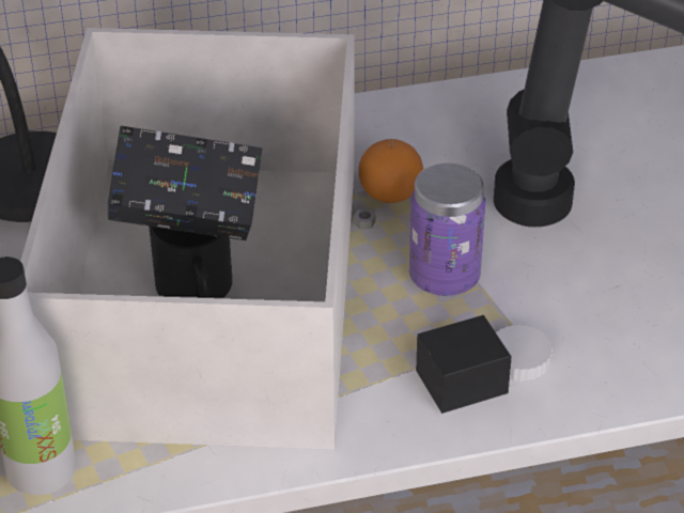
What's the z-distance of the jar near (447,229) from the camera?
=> 1.54 meters
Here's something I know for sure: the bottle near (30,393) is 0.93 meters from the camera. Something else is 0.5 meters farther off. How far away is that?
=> 1.43 meters
